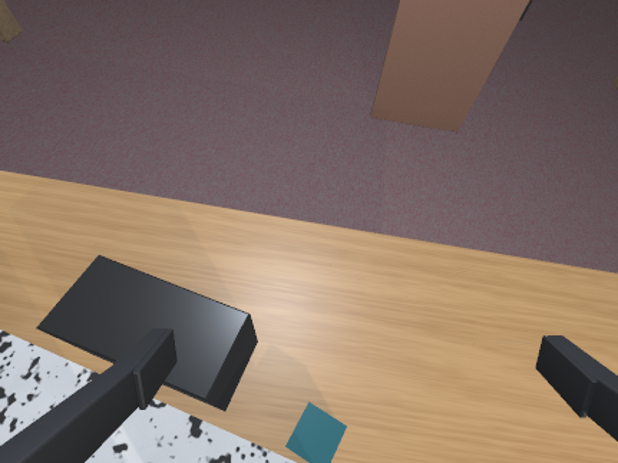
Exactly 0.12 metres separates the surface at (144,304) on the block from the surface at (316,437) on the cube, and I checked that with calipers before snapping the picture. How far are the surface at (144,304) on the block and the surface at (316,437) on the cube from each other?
0.12 metres
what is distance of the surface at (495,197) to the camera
roughly 1.065 metres
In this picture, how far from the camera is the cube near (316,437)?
roughly 0.184 metres
